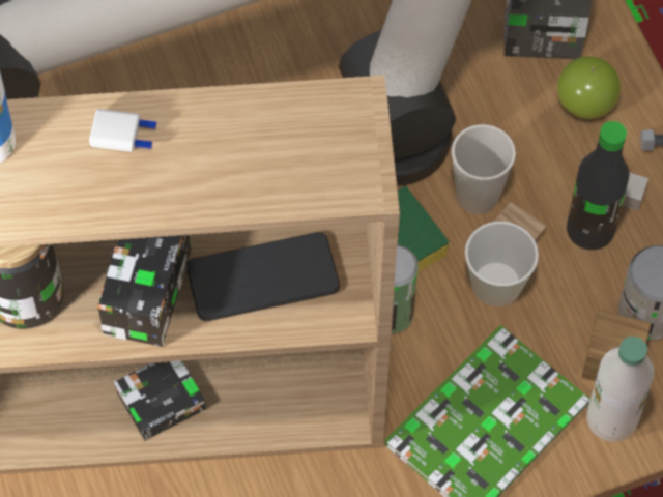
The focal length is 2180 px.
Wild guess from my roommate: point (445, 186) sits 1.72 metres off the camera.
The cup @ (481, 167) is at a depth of 2.68 metres.
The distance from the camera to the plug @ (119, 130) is 2.05 metres.
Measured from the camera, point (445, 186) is 2.7 metres away.
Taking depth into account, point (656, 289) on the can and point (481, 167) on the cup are 0.29 metres apart.
